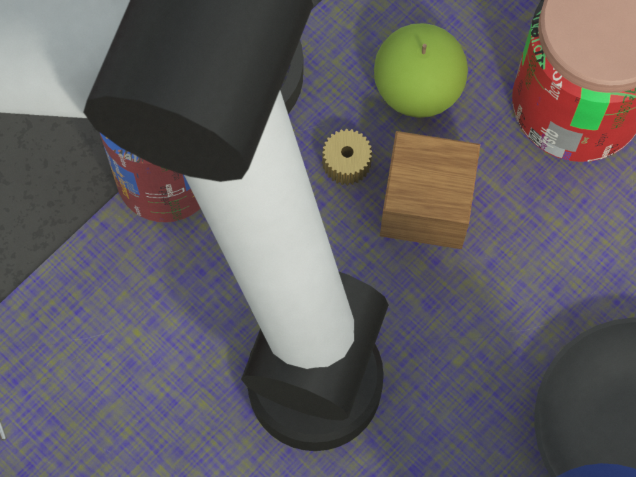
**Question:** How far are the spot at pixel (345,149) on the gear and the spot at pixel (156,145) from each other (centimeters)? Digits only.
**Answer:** 47.3

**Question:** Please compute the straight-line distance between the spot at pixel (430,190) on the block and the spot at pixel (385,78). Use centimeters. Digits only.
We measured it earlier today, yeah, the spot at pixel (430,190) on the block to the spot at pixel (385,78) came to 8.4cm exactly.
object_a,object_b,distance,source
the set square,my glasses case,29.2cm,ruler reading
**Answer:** 8.4

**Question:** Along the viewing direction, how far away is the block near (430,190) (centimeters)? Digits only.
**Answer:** 101.5

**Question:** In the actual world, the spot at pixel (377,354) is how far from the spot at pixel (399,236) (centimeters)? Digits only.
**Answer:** 8.9

